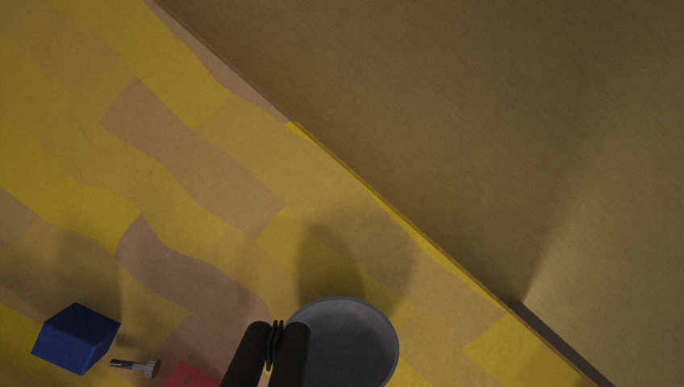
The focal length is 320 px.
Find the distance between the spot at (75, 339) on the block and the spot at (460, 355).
30.2 cm
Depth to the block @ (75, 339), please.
23.5 cm
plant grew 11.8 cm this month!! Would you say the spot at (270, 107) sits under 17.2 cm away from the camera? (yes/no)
No
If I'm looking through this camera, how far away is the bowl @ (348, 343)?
26.8 cm
